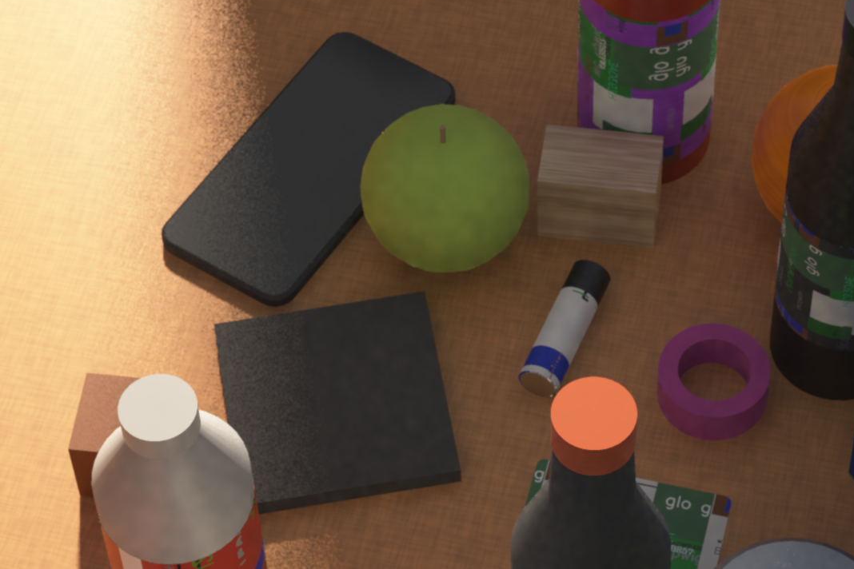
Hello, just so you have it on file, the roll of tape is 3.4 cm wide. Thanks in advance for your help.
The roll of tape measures 3.4 cm across.
